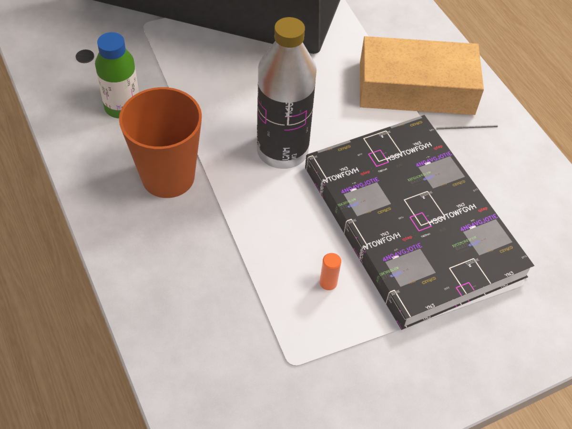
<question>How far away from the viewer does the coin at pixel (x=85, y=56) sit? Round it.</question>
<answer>Around 104 cm.</answer>
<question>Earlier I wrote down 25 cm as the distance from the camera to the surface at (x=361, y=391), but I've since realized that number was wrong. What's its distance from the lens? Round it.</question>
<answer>Around 80 cm.</answer>
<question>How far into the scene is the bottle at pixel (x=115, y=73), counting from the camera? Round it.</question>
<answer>Around 92 cm.</answer>
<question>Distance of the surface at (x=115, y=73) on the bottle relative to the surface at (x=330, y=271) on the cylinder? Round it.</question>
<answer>Around 34 cm.</answer>
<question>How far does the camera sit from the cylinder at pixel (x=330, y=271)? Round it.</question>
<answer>Around 82 cm.</answer>
